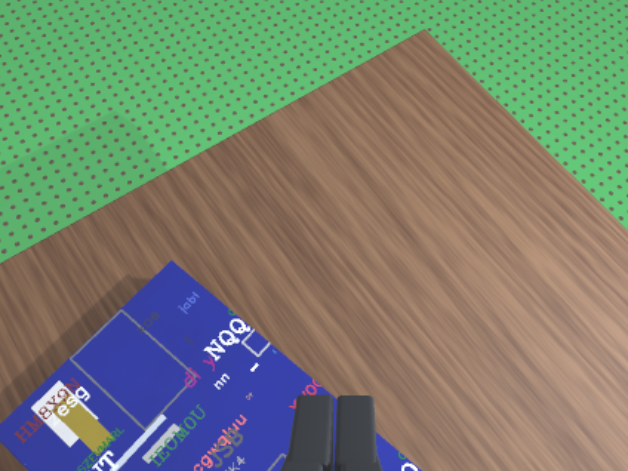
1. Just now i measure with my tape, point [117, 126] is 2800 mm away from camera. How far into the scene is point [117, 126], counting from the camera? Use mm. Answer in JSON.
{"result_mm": 2800}
